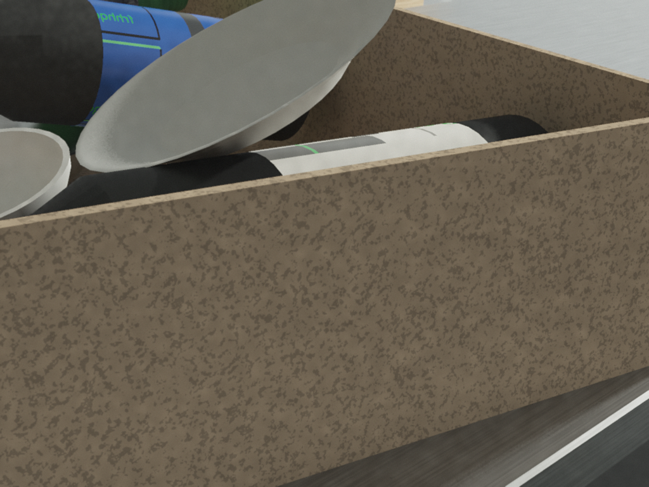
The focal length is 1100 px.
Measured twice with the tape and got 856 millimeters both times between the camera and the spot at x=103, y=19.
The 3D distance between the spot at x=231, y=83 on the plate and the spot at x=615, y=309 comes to 299 millimeters.
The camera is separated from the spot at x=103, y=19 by 856 millimeters.
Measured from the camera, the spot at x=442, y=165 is 540 millimeters away.
